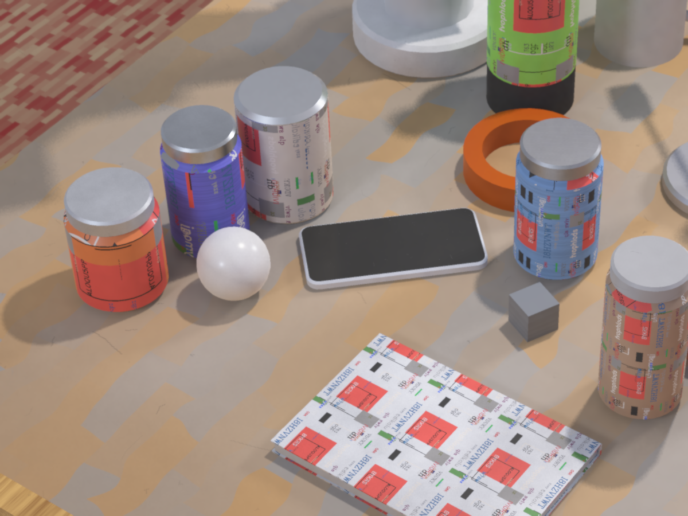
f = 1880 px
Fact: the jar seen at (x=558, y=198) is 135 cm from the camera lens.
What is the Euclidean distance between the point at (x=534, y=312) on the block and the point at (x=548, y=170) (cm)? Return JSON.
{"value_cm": 10}
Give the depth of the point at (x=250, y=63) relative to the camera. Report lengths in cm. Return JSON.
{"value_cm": 163}
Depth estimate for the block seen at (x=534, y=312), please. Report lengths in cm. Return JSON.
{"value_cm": 135}
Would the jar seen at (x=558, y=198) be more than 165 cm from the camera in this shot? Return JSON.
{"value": false}
